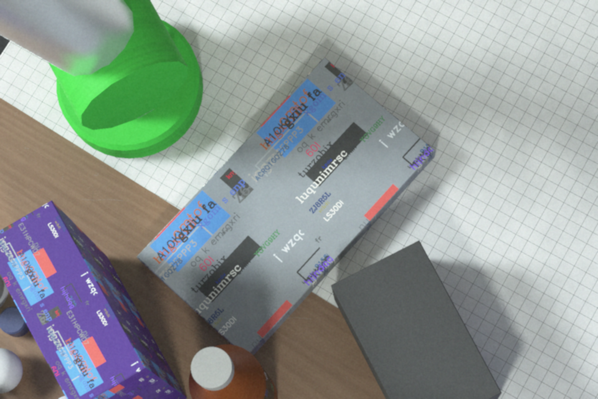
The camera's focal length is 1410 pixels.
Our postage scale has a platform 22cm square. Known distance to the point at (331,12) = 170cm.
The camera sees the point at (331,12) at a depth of 170cm.
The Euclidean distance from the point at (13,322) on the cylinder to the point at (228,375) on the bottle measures 40cm.
